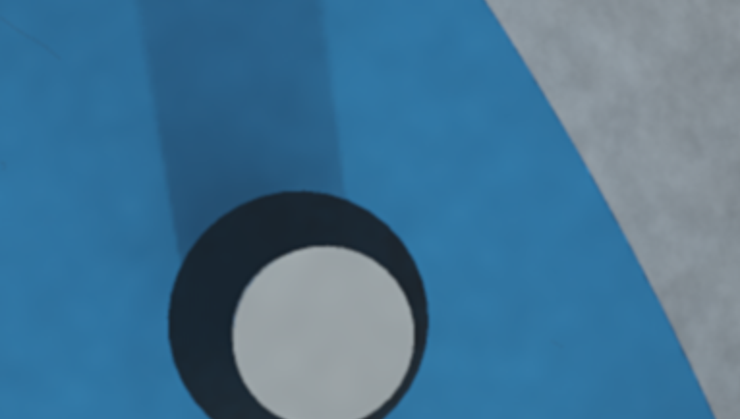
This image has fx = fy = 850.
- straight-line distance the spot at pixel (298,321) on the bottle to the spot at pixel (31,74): 191 mm
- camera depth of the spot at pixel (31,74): 282 mm
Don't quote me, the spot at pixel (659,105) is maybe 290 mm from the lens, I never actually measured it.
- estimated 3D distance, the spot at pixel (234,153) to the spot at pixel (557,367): 140 mm
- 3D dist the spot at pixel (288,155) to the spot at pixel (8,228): 102 mm
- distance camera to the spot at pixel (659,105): 1031 mm
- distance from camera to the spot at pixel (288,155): 296 mm
